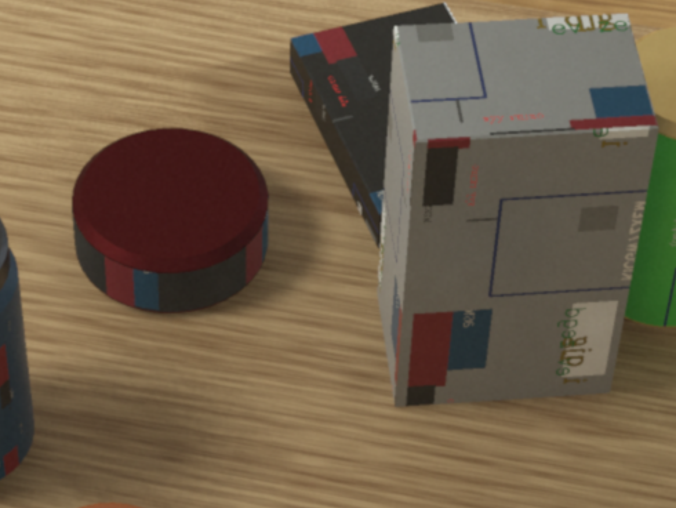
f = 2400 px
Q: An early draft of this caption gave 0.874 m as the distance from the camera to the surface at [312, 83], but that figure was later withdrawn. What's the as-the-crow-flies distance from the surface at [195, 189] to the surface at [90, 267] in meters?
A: approximately 0.056 m
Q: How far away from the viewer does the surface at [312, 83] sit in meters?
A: approximately 1.097 m
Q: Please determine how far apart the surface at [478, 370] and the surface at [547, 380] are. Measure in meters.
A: approximately 0.031 m
